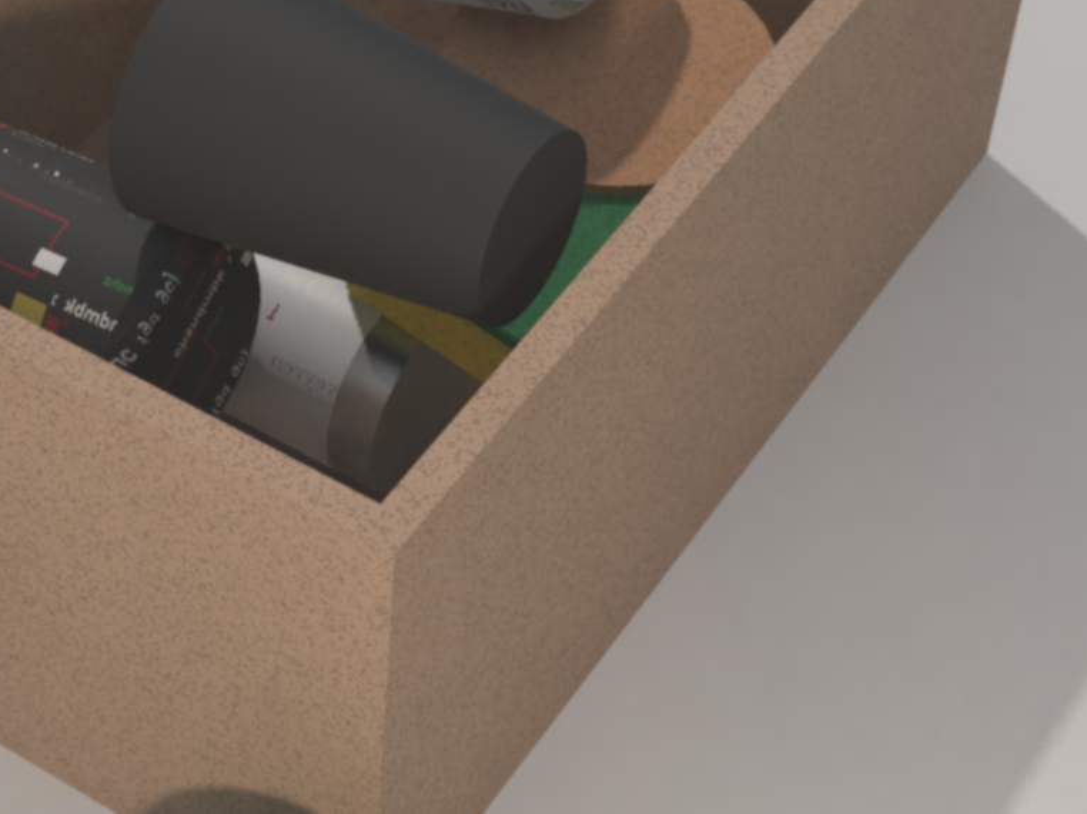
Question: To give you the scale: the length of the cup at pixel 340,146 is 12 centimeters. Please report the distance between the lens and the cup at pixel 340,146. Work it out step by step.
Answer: Physical size ≈ 12.0 cm (from the question)
Opposite edges: (130, 61), (578, 210)
Apparent size = √((578 - 130)² + (210 - 61)²) = 472 px
Focal length ≈ 3270 px
Depth = focal length × physical size / apparent size = 3270 × 12.0 / 472 = 83.1 cm
